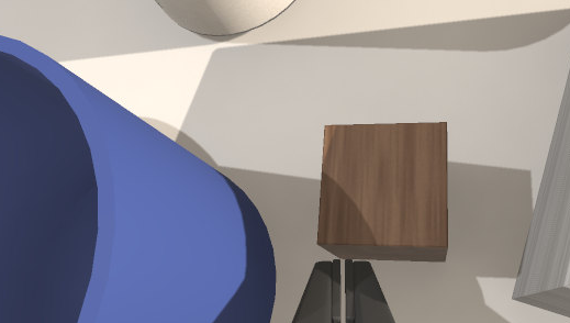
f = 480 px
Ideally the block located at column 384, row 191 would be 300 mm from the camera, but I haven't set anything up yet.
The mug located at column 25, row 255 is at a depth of 166 mm.
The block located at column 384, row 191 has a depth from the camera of 115 mm.
